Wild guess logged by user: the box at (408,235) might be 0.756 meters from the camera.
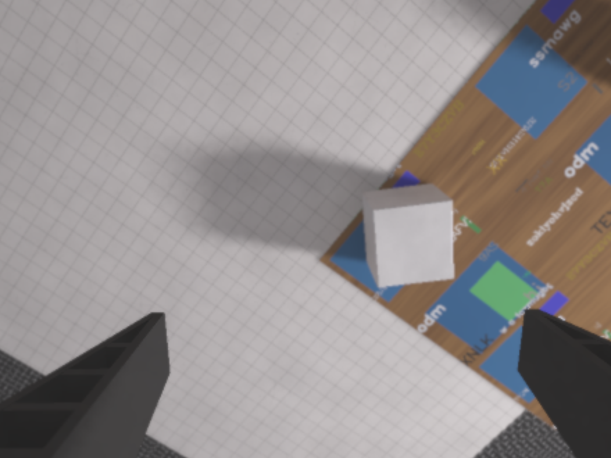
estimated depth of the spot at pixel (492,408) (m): 0.55
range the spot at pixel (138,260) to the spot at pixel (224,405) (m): 0.177
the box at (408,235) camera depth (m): 0.424
